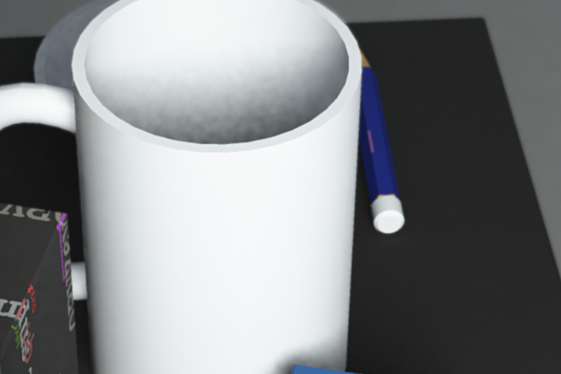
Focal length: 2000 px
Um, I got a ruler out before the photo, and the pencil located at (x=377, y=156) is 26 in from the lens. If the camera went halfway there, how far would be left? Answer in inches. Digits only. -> 13
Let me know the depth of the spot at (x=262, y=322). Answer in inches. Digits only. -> 21.4
